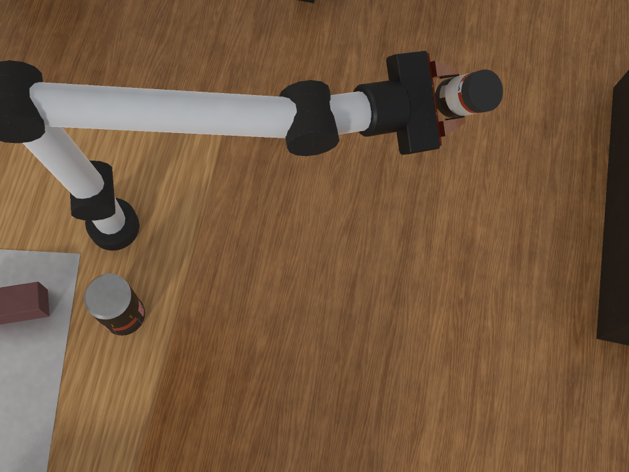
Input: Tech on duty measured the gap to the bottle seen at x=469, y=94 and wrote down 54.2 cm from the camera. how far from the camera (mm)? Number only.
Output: 542
